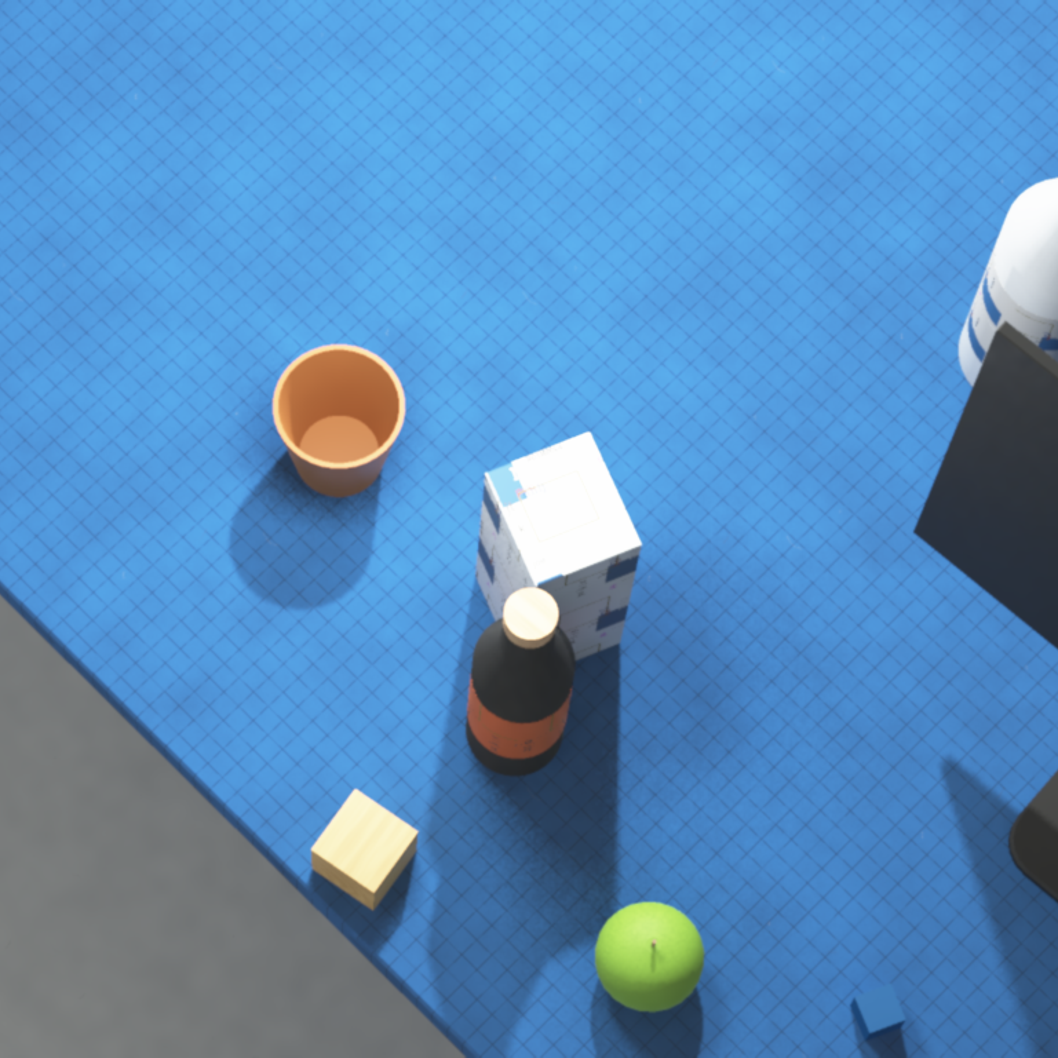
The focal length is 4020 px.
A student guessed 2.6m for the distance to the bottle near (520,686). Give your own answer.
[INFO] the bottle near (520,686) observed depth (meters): 2.3
